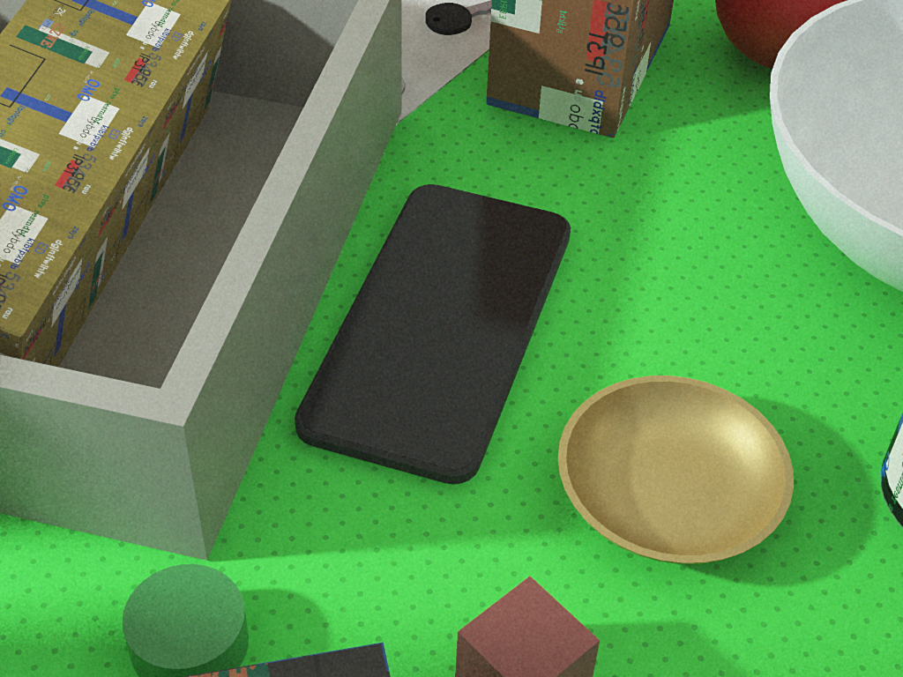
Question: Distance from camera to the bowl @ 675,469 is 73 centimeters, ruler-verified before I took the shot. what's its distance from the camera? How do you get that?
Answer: Distance ≈ 73.0 cm (given)
There's nothing to calculate: the depth is 73.0 cm.
